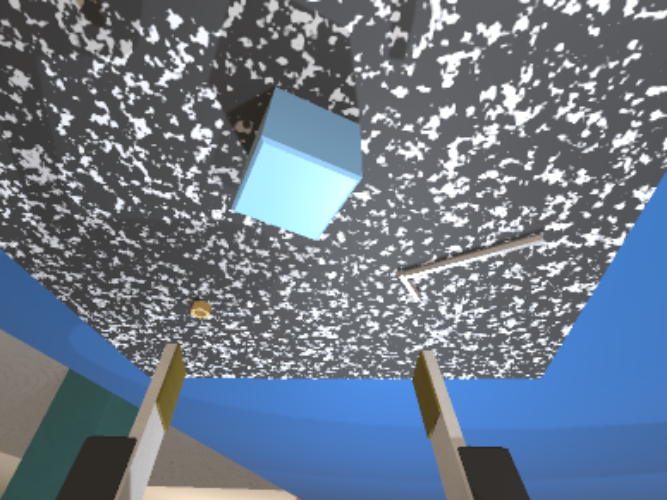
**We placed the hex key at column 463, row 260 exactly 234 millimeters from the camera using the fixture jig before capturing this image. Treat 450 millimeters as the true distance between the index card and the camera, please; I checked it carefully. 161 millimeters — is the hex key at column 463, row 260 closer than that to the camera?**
no

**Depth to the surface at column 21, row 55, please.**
That's 145 millimeters.

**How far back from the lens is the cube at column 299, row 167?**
The camera is 138 millimeters from the cube at column 299, row 167.

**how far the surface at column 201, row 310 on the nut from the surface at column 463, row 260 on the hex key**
191 millimeters

